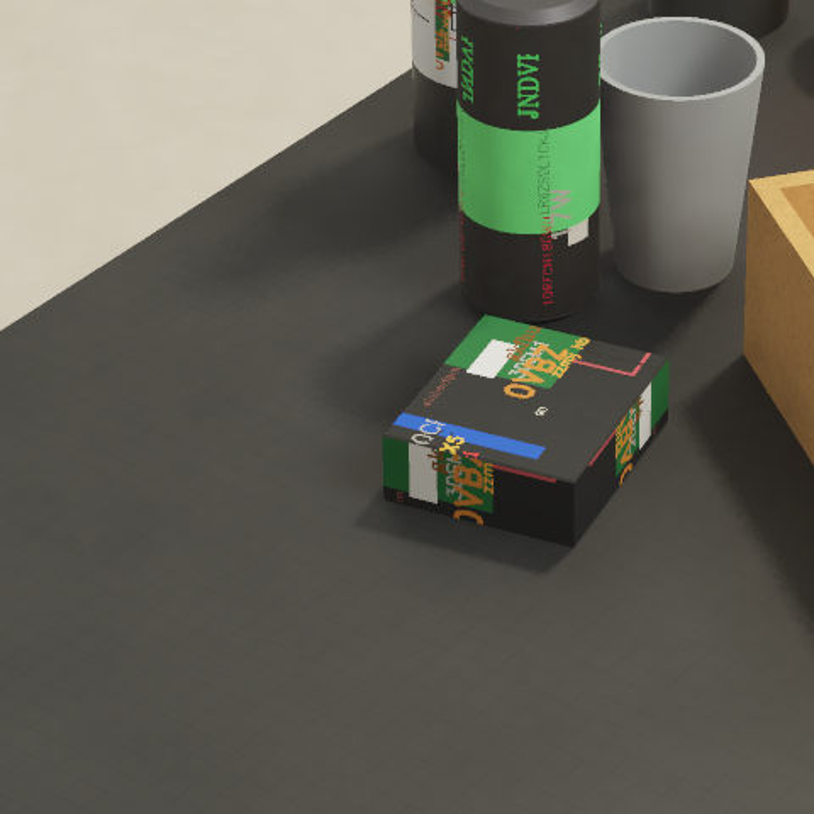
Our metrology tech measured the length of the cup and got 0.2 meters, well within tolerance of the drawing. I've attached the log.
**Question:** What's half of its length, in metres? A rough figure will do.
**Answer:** 0.1 meters

